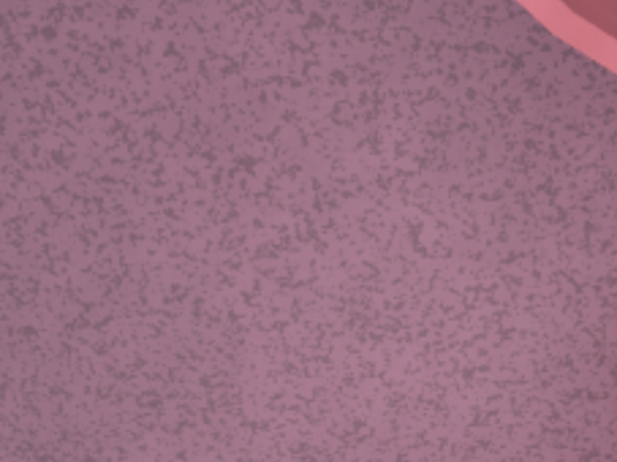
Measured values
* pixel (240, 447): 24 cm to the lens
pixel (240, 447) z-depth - 24 cm
